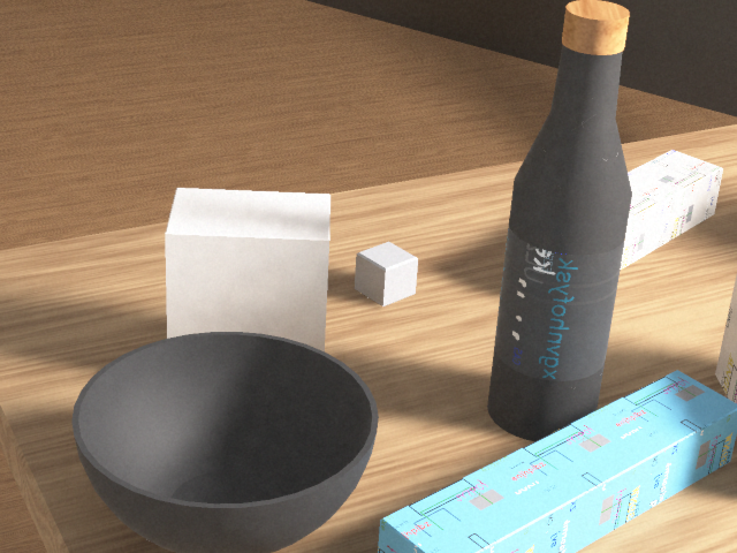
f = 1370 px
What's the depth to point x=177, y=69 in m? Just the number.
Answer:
3.602
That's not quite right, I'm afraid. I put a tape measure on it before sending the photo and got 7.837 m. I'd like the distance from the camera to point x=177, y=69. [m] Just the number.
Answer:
7.837
